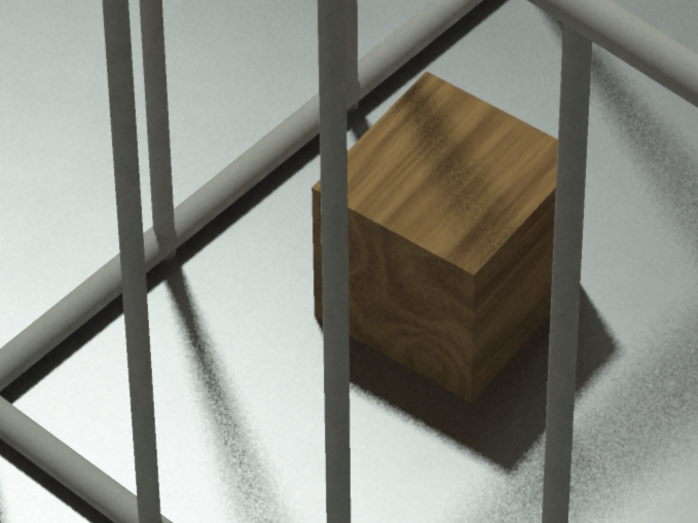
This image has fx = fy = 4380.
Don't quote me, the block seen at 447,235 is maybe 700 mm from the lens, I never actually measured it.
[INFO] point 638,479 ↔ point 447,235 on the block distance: 59 mm
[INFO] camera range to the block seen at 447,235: 809 mm
